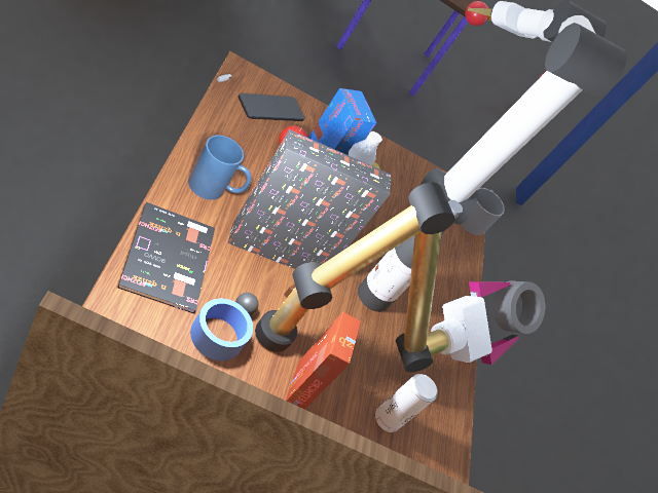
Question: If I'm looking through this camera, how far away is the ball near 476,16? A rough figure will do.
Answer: 1.79 m

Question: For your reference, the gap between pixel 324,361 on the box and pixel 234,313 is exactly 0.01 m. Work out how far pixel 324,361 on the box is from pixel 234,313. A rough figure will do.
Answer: 0.01 m can't be right. It looks like about 0.21 m.

